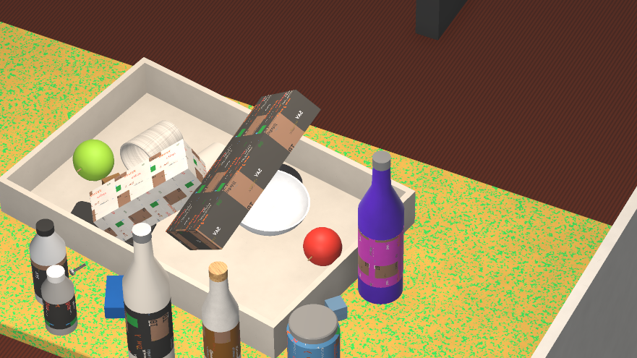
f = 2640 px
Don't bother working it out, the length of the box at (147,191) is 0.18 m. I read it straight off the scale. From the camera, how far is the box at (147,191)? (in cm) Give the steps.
Real size = 18.0 cm (as stated)
Edge pixels: (95, 223), (203, 162)
Size in the image = √((203 − 95)² + (223 − 162)²) = 124 px
Distance from the camera = focal length × real size ÷ size in the image = 2640 × 18.0 ÷ 124 = 383.2 cm
